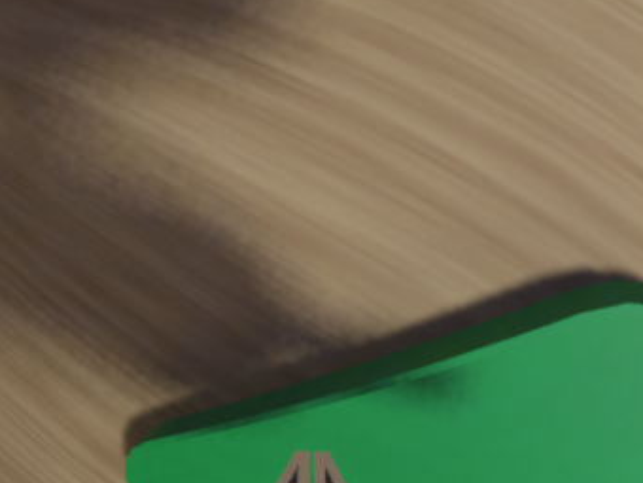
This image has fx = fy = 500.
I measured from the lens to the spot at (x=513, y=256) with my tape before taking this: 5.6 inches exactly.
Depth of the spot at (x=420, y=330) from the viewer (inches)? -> 6.3 inches.
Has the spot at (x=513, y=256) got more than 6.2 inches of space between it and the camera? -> No.
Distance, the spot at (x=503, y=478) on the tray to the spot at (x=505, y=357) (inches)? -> 2 inches.
